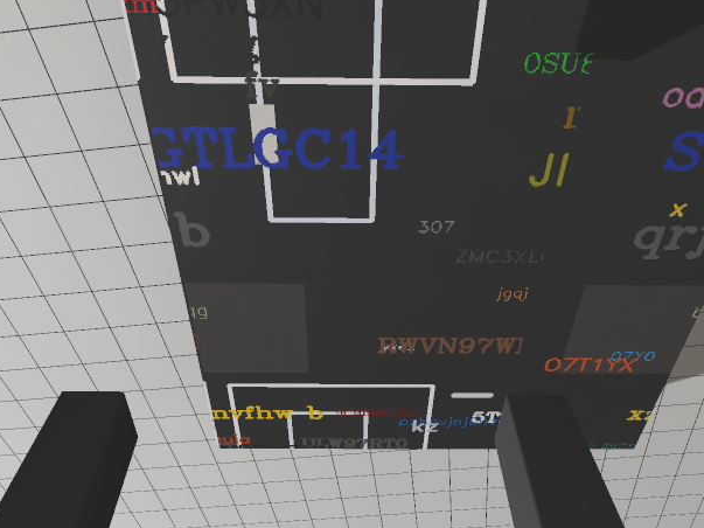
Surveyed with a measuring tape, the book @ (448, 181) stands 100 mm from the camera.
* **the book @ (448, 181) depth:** 100 mm
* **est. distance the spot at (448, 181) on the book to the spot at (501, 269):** 21 mm
